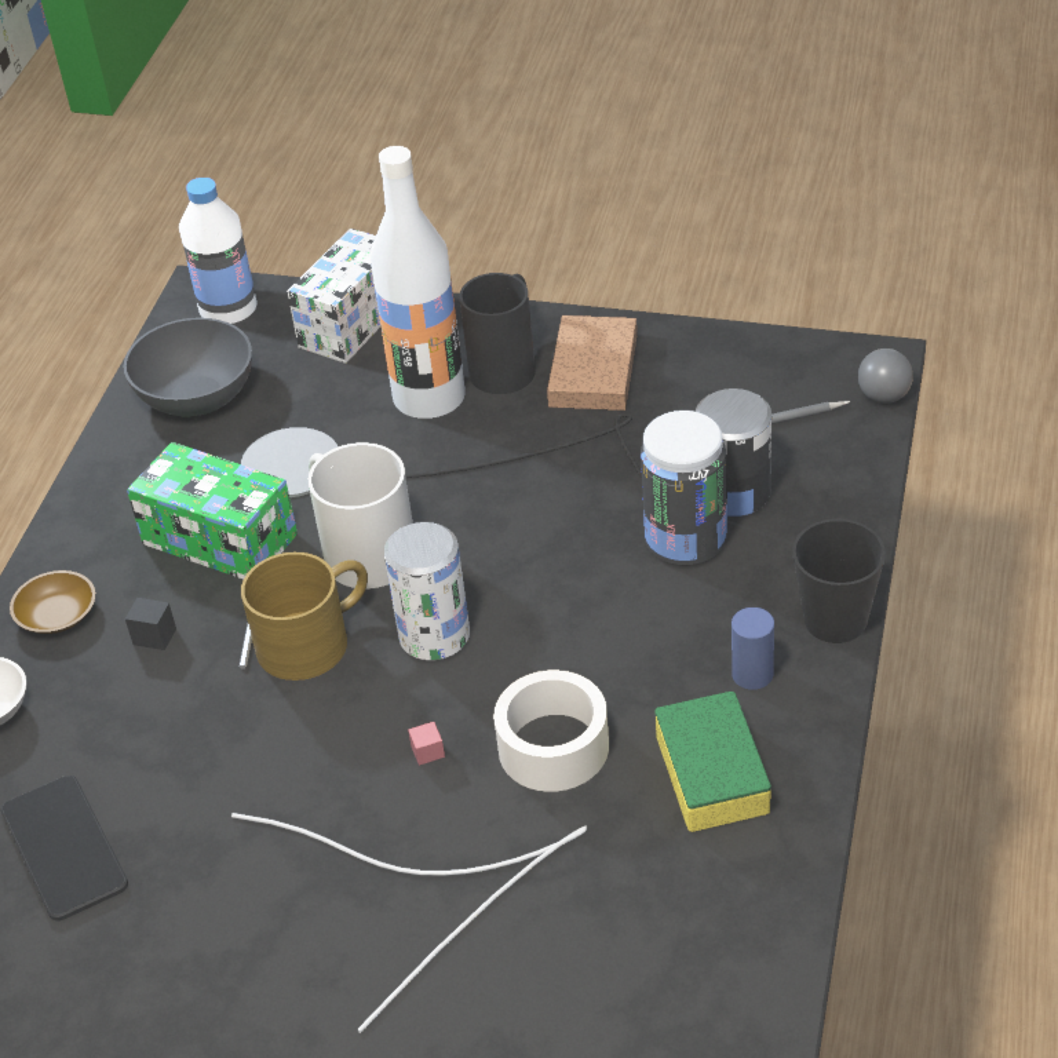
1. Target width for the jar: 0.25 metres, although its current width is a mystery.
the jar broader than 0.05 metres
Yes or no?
Yes
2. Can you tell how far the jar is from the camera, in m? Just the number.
1.92
